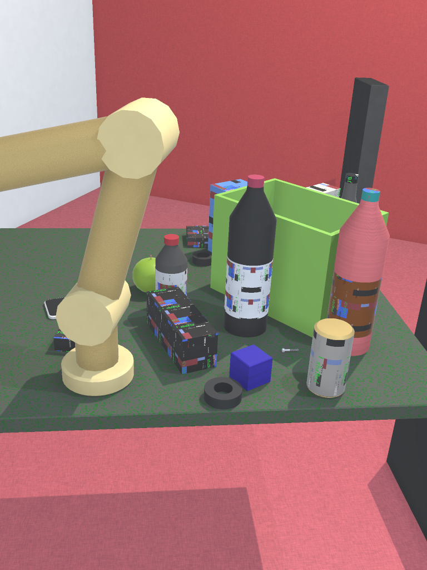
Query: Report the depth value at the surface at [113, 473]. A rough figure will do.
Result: 209 centimeters.
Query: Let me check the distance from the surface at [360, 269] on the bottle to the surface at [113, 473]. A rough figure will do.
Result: 137 centimeters.
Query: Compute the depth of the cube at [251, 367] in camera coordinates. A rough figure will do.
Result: 101 centimeters.
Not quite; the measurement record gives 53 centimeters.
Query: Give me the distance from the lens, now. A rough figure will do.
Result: 53 centimeters.
